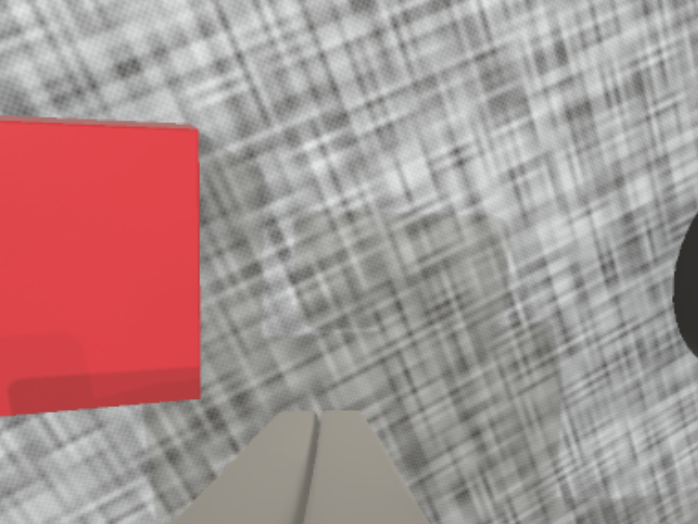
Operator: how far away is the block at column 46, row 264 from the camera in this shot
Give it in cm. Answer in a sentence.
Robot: The camera is 11.6 cm from the block at column 46, row 264.
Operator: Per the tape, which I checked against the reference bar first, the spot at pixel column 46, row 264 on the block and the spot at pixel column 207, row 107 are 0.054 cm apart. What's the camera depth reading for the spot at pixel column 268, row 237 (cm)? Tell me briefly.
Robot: Maybe 18.4 cm.
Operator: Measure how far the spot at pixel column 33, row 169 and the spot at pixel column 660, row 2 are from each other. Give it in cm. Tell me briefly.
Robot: Around 20 cm, point to point.
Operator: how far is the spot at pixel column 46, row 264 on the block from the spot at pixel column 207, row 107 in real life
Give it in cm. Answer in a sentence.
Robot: Roughly 7.2 cm. The 0.054 cm figure must have the wrong number or unit.
